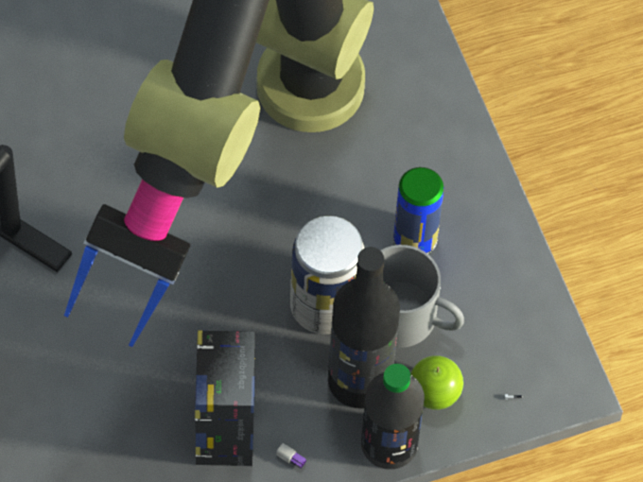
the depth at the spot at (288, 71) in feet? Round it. 13
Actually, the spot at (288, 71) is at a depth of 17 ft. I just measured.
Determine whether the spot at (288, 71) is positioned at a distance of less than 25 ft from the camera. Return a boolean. True
